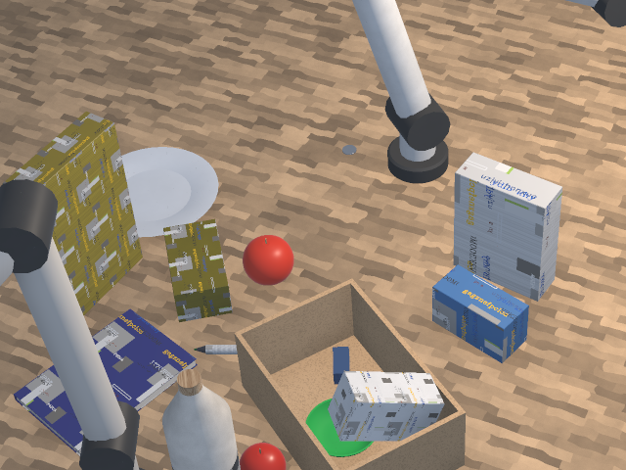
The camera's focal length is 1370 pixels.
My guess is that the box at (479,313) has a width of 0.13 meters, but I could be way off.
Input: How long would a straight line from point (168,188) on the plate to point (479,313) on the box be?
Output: 0.64 meters
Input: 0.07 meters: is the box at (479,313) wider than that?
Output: Yep
